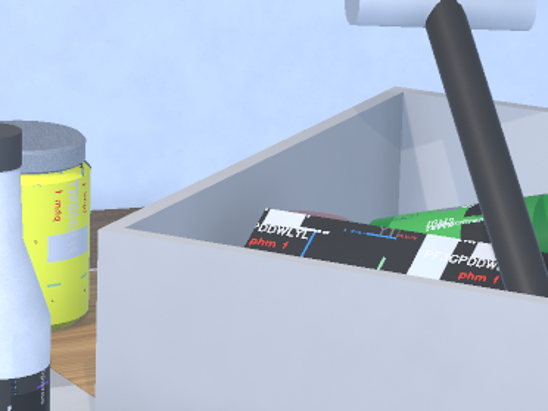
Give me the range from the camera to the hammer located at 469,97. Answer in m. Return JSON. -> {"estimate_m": 2}
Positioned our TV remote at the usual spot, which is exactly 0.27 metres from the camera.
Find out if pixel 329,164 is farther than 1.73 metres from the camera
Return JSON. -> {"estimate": true}
